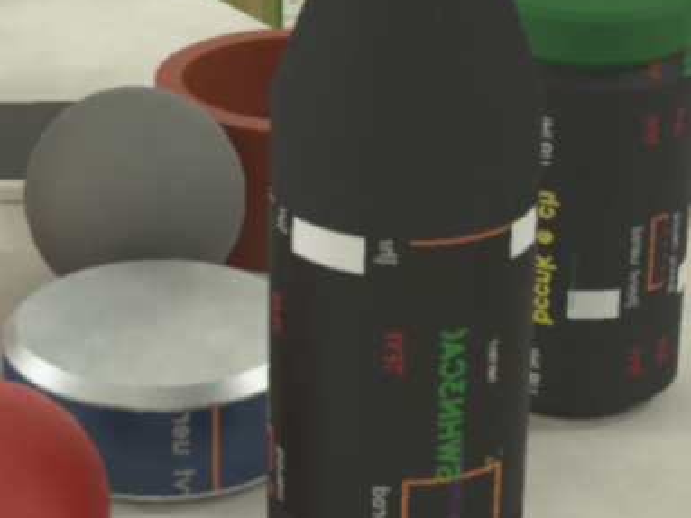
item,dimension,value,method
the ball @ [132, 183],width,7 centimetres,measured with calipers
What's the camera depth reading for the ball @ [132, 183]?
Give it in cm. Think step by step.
Physical size = 7.0 cm, as given
Opposite edges: (24, 187), (240, 169)
Apparent size = √((240 − 24)² + (187 − 169)²) = 217 px
Focal length ≈ 2580 px
Depth = focal length × physical size / apparent size = 2580 × 7.0 / 217 = 83.2 cm
